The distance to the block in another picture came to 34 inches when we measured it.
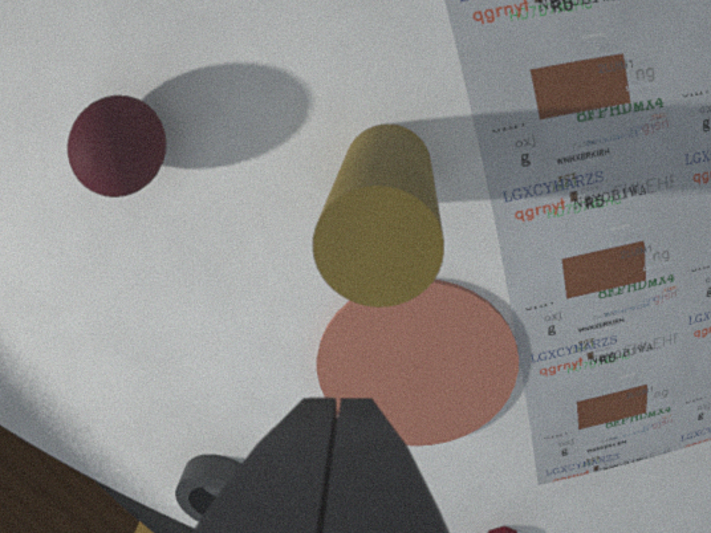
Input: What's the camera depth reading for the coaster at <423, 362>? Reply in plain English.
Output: The range from the camera to the coaster at <423, 362> is 10 inches.
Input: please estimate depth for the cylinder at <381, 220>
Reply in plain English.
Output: Measured from the camera, the cylinder at <381, 220> is 6 inches away.
